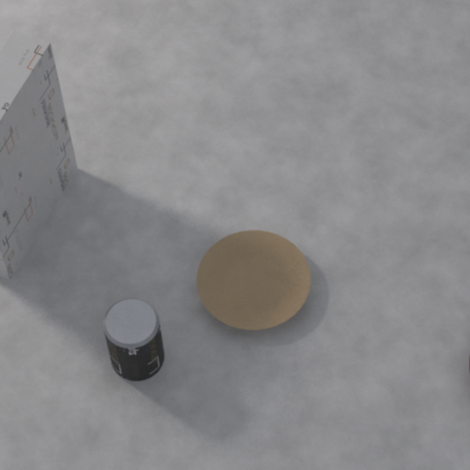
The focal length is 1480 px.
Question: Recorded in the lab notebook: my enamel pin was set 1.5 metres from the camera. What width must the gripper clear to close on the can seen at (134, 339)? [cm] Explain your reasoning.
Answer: Distance from the camera ~ 194.4 cm
Edge pixels: (107, 345), (161, 333)
Apparent span = sqrt((161 - 107)**2 + (345 - 333)**2) = 55 px
True span = distance from the camera * apparent span / focal length = 194.4 * 55 / 1480 = 7.2 cm
